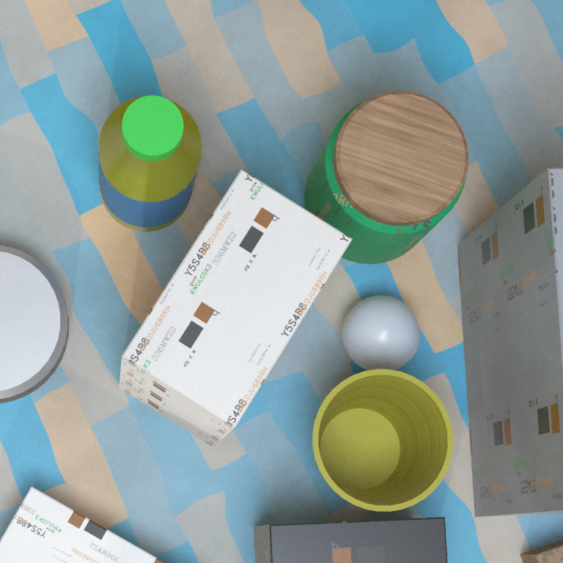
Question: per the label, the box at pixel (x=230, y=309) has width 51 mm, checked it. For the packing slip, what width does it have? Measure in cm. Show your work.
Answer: Physical size = 5.1 cm (as stated)
No estimate is needed, so the answer is 5.1 cm.
